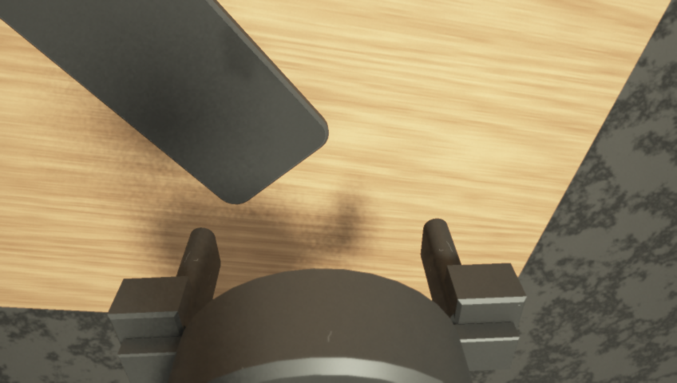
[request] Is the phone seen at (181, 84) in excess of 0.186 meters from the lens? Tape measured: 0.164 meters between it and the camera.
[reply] no
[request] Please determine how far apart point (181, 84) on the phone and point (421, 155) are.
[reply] 0.097 meters
